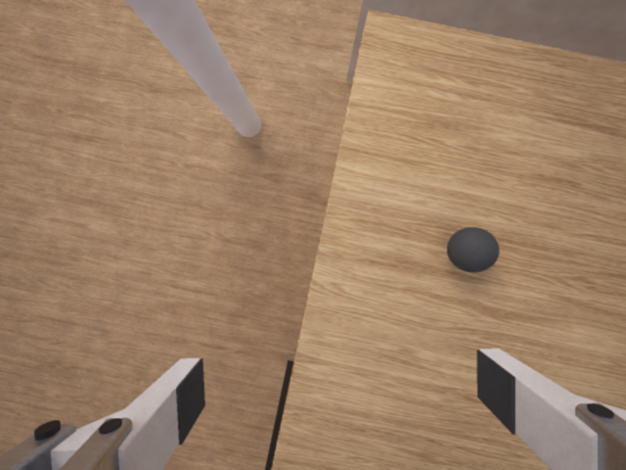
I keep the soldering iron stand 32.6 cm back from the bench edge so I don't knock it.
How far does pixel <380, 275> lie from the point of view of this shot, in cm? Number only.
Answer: 37.4
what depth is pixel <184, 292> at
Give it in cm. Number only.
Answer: 103.1
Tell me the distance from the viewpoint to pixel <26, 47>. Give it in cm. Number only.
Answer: 99.7
